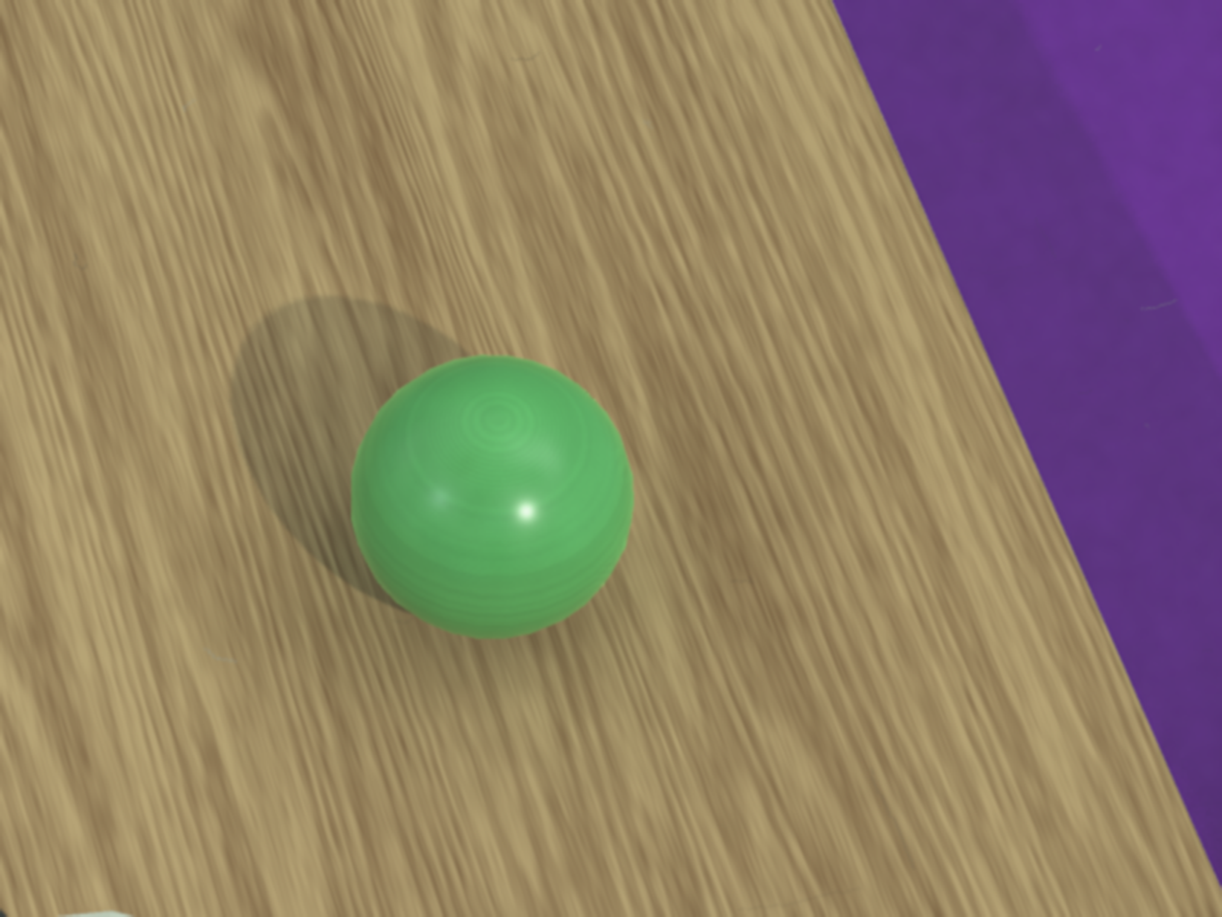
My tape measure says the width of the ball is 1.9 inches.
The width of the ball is 1.9 inches.
